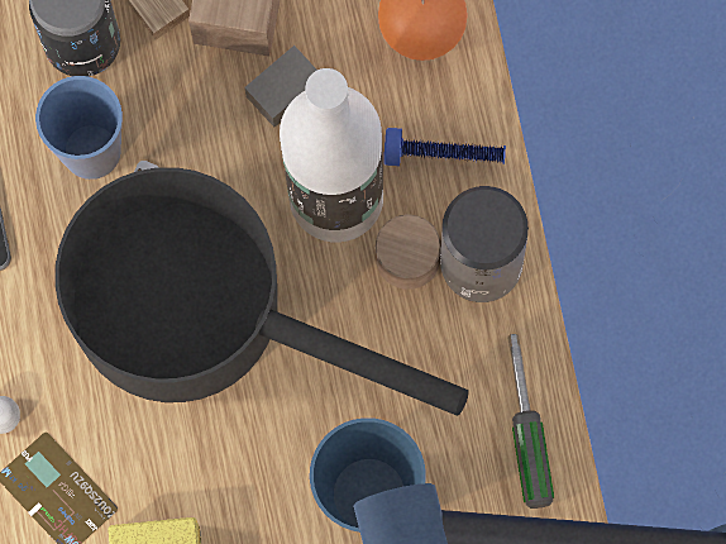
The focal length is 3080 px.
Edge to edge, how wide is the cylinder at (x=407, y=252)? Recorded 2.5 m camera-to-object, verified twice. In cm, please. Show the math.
Depth: about 250.0 cm (given)
Endpoints: (376, 251), (440, 251)
Apparent size = 440 - 376 = 64 px
True size = depth * apparent size / focal length = 250.0 * 64 / 3080 = 5.2 cm
